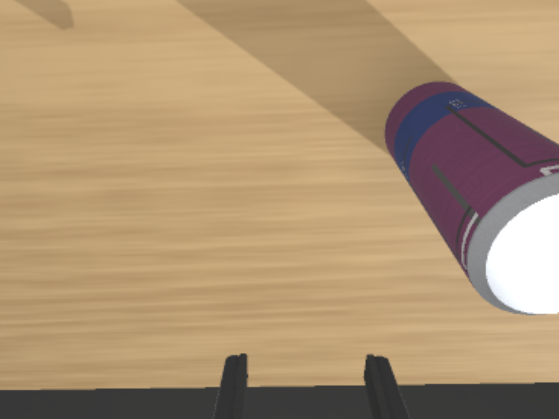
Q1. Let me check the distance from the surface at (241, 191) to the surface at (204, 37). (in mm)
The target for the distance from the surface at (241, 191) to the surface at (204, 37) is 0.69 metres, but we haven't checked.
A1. About 92 millimetres

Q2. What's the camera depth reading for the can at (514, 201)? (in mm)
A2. About 128 millimetres

